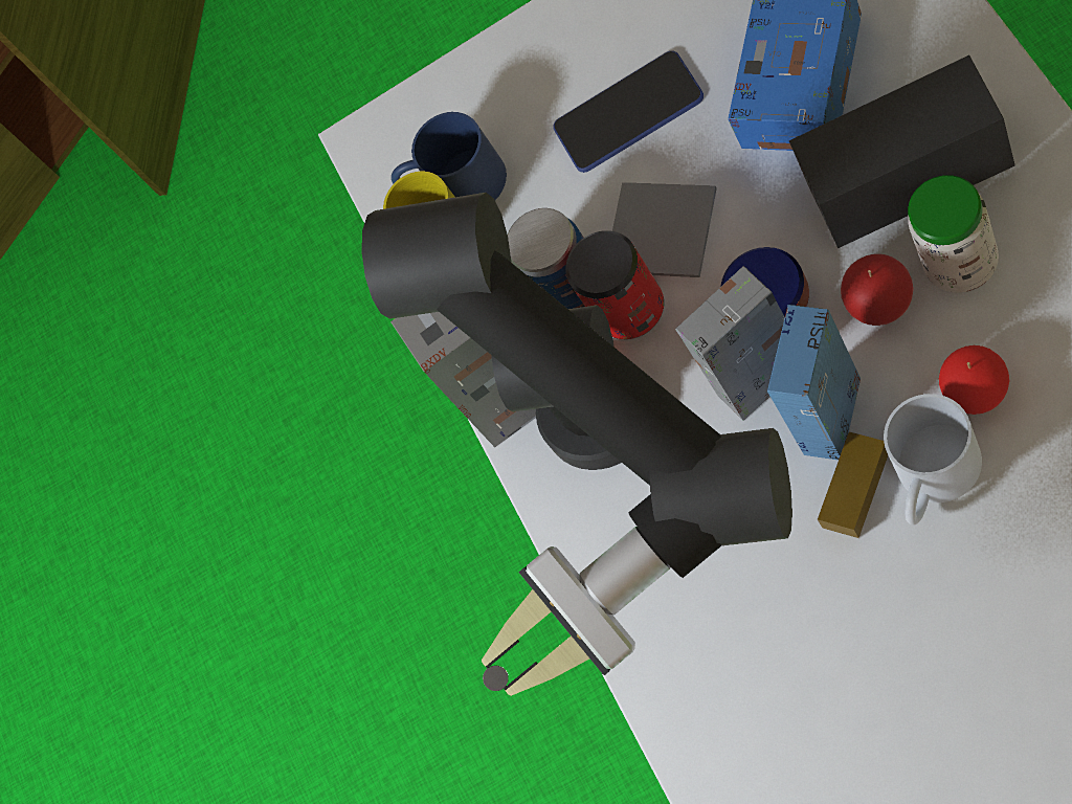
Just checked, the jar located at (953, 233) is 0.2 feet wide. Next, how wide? 0.2 feet
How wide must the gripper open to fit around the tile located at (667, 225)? 0.3 feet
